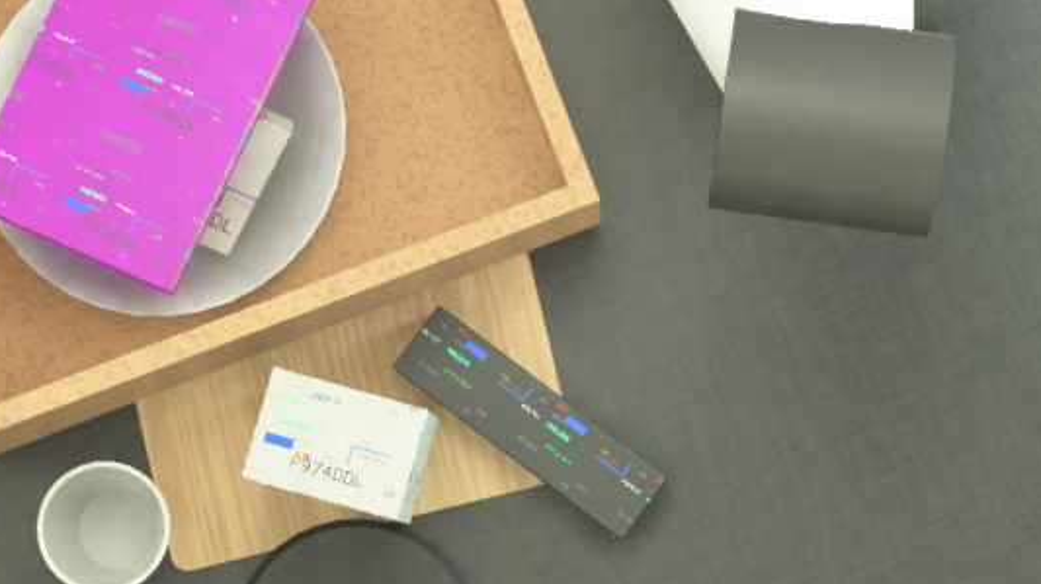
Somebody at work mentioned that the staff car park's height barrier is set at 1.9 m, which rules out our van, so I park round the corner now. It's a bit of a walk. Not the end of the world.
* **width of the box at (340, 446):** 0.06 m
